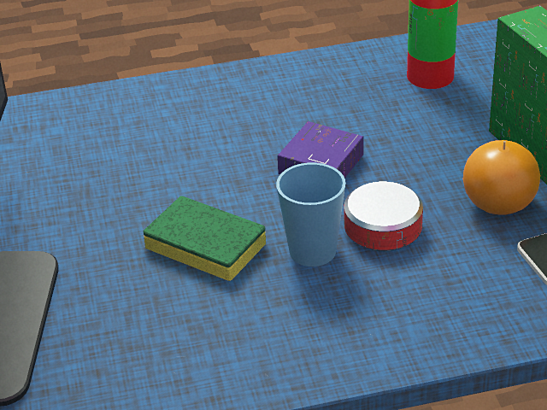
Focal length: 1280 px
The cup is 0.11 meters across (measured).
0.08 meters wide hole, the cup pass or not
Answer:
nope
